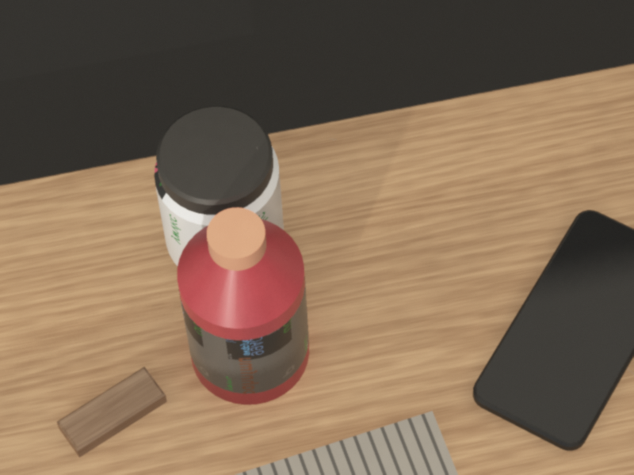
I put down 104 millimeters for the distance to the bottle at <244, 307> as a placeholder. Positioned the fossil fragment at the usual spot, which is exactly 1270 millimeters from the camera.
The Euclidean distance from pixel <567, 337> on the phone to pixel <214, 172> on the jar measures 222 millimeters.
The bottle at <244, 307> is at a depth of 1073 millimeters.
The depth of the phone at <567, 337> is 1168 millimeters.
